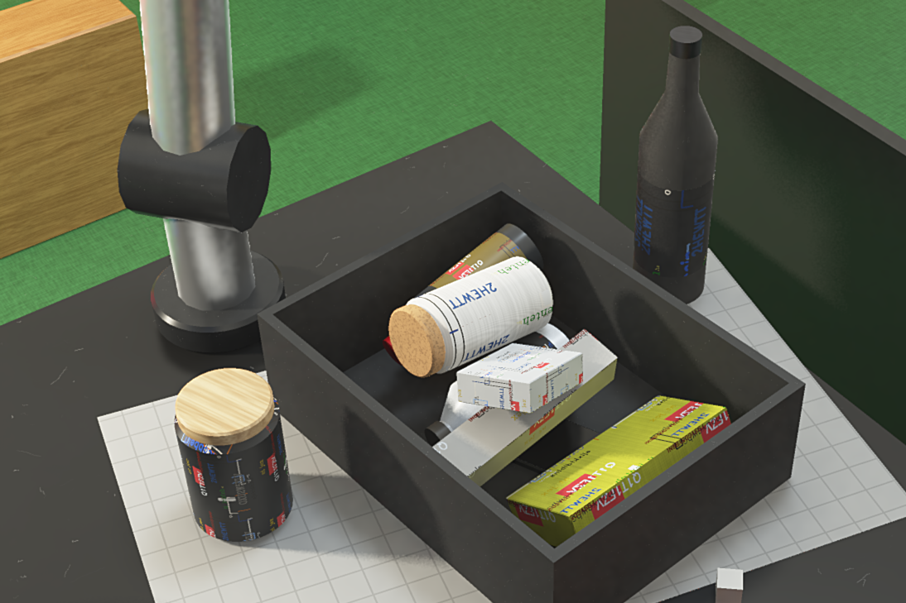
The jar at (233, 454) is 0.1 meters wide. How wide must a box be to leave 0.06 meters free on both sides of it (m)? 0.22 meters
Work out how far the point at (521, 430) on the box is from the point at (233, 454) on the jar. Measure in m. Approximately 0.29 meters
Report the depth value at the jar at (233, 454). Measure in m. Approximately 1.54 meters
